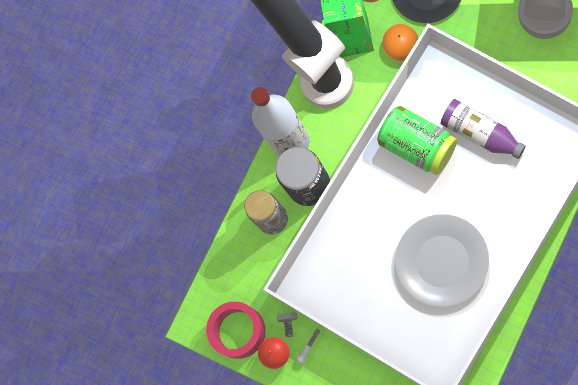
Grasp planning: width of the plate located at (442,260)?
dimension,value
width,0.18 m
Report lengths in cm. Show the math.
True size = 18.0 cm, as given
No estimate is needed, so the answer is 18.0 cm.
